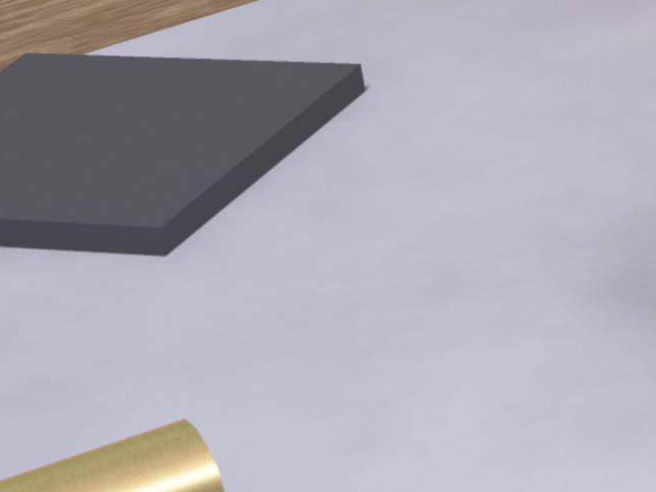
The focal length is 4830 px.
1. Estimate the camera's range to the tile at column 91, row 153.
~1.166 metres
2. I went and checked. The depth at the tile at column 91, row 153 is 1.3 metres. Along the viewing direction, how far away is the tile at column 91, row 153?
1.3 metres
